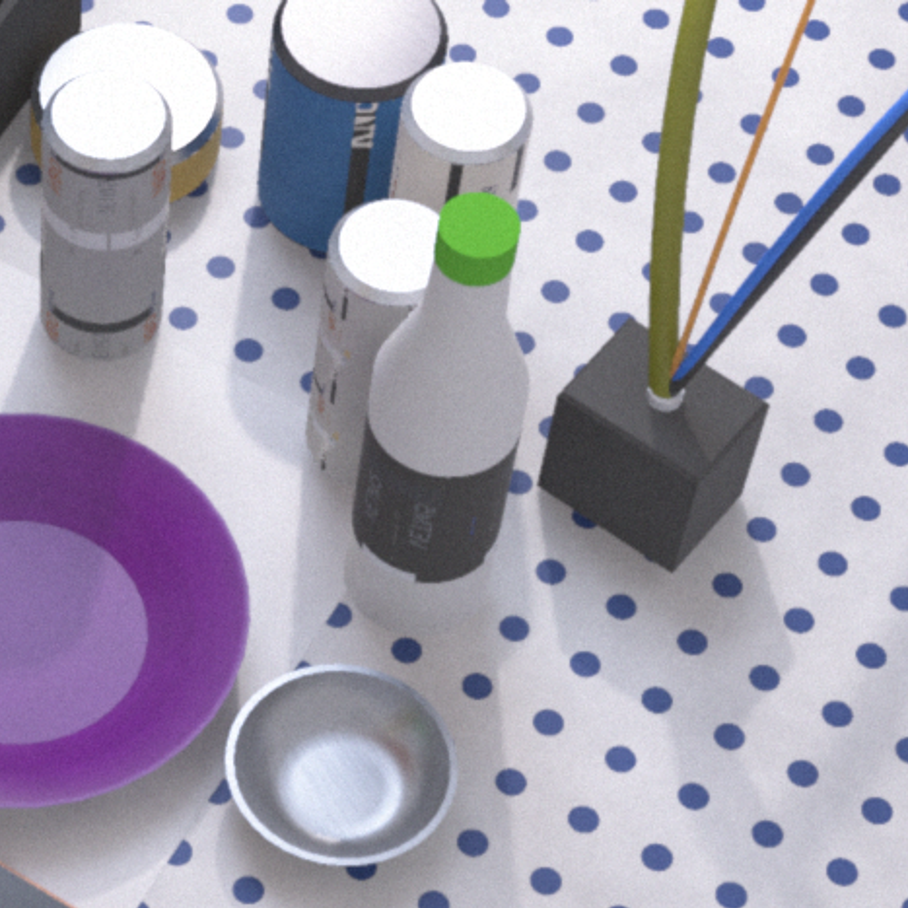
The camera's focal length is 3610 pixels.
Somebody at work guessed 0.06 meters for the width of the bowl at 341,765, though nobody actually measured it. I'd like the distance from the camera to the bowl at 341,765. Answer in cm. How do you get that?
Actual size ~ 9.2 cm
Edge pixels: (226, 765), (457, 765)
Apparent size = 457 - 226 = 231 px
Depth = focal length * actual size / apparent size = 3610 * 9.2 / 231 = 143.8 cm
